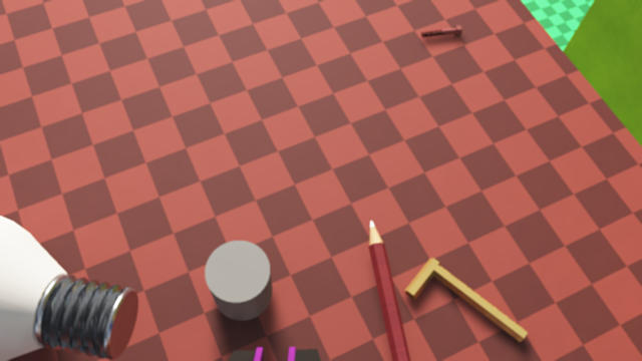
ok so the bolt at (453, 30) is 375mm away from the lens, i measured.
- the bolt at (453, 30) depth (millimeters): 375
